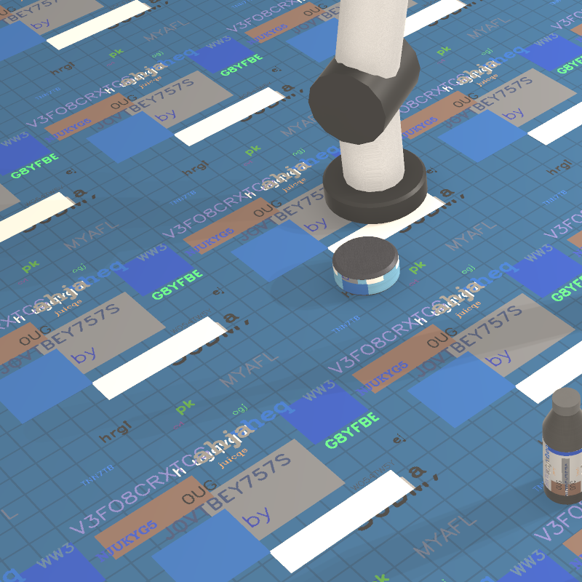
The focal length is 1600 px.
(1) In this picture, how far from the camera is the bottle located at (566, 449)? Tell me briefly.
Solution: 1.7 meters from the camera.
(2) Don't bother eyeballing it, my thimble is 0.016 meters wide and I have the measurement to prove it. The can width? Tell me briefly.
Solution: Around 0.08 meters, I'd say.
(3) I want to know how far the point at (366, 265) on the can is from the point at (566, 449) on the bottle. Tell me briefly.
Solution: roughly 0.45 meters
